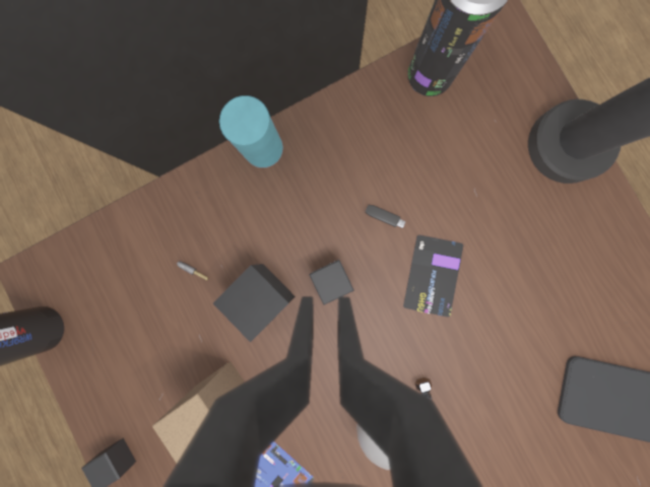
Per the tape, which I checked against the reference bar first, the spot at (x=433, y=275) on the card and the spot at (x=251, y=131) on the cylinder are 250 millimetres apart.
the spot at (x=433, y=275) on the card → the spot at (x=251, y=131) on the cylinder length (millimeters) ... 250
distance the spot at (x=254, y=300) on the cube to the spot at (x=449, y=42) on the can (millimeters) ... 298
